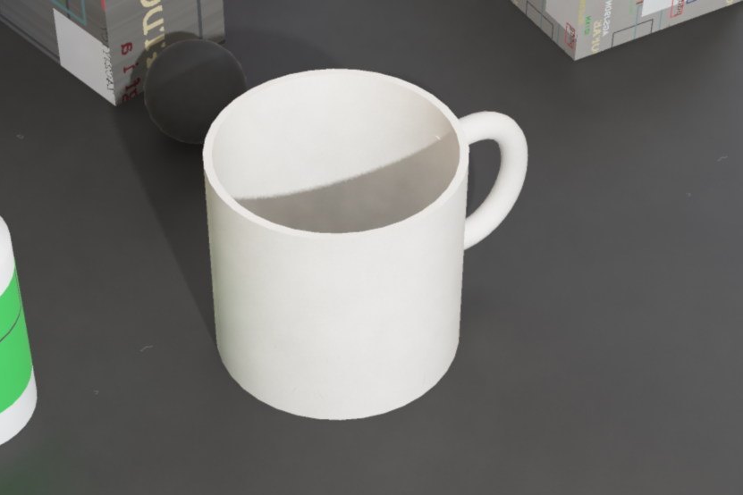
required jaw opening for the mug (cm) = 9.6
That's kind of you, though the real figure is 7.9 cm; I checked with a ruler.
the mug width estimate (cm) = 7.9
